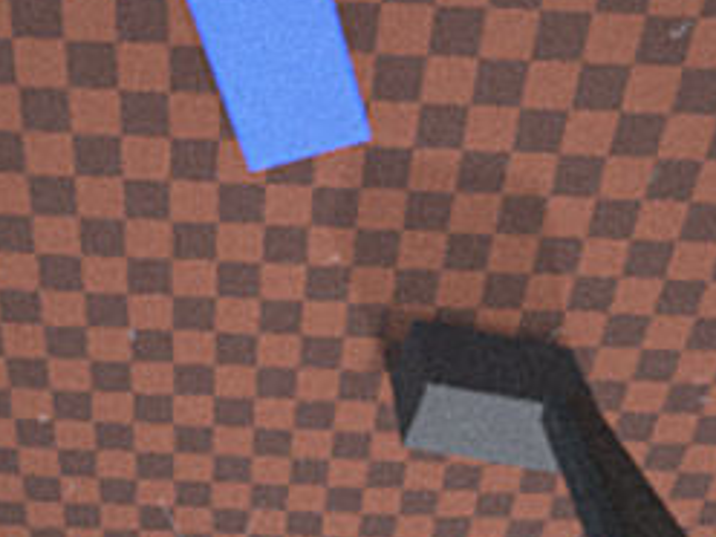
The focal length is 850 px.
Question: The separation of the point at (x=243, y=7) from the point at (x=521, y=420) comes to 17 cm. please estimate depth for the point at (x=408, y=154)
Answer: That's 28.4 cm.

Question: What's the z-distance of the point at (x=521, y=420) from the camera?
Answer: That's 30.7 cm.

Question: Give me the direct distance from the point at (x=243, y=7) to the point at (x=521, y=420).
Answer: It's 17 cm.

